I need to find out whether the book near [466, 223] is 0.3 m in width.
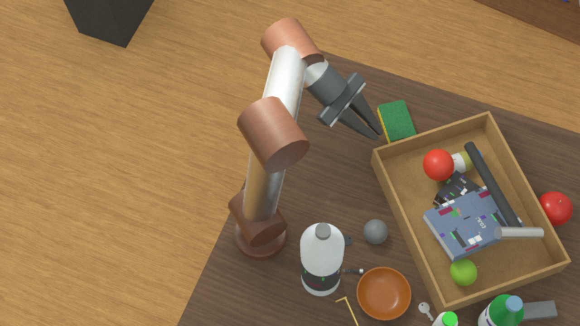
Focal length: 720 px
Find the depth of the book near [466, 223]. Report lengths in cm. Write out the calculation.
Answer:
Physical size: about 16.2 cm
Edges: (436, 238), (499, 209)
Size in the image = sqrt((499 - 436)^2 + (238 - 209)^2) = 69 px
Distance = focal length * physical size / size in the image = 720 * 16.2 / 69 = 169.0 cm
